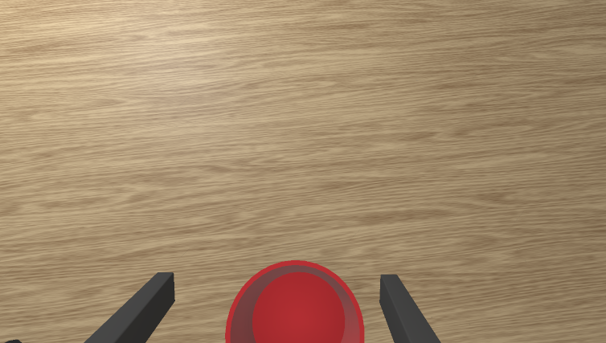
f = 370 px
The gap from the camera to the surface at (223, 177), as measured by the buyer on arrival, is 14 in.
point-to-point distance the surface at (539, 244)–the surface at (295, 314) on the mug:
9 in.
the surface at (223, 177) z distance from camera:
14 in.
